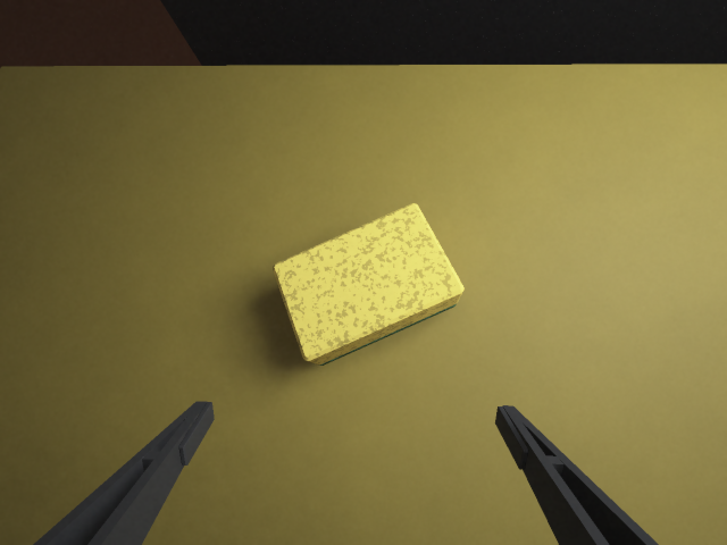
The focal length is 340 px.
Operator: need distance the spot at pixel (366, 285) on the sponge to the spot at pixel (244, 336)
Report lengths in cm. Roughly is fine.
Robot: 10 cm
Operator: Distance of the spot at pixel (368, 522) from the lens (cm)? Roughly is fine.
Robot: 19 cm
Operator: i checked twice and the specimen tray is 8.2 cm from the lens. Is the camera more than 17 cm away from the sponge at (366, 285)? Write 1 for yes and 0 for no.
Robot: 1
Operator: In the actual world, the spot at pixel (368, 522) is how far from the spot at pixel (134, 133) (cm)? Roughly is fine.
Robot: 37 cm
